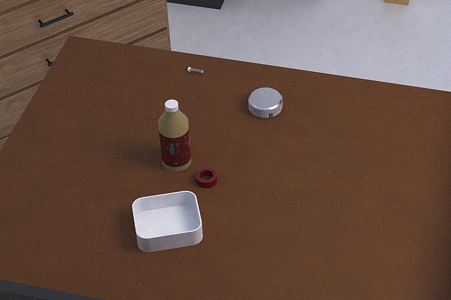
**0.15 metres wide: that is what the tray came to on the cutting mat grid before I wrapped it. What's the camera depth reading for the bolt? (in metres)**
2.75 metres.

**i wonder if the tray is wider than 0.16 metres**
No.

